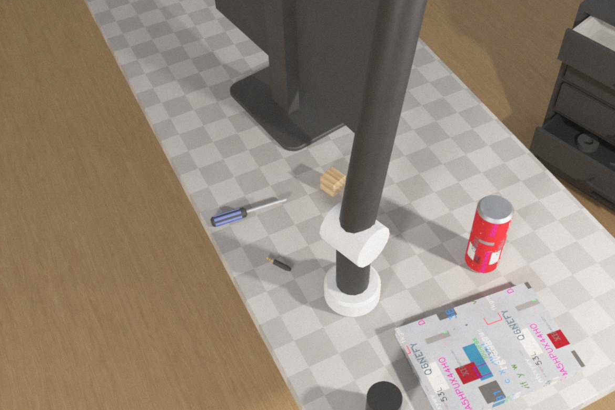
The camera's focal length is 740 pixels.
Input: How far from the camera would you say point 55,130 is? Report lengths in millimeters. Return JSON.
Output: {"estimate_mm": 2587}
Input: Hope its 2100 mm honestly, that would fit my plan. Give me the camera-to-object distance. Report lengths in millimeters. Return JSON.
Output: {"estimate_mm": 2587}
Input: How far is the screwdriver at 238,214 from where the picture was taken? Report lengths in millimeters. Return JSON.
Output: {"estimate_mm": 1220}
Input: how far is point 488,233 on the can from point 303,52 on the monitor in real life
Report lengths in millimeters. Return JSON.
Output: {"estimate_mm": 450}
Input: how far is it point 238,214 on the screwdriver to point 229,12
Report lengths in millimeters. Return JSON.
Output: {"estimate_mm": 454}
